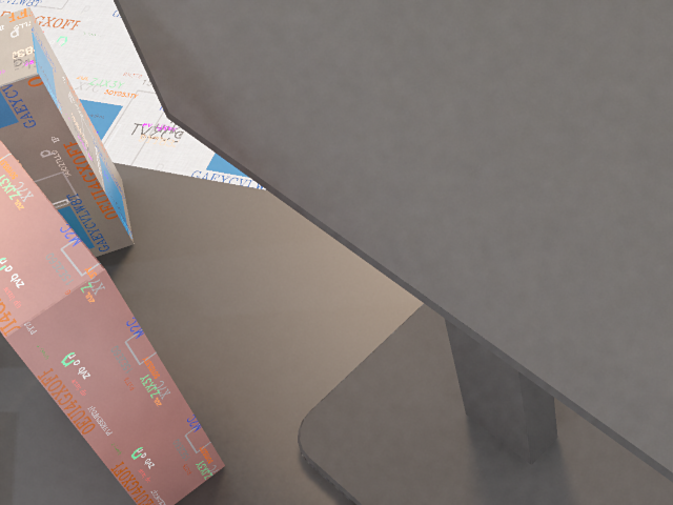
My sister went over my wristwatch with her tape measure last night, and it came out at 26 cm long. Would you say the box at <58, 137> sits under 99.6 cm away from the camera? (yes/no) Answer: yes
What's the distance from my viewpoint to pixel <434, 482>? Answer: about 70.9 cm
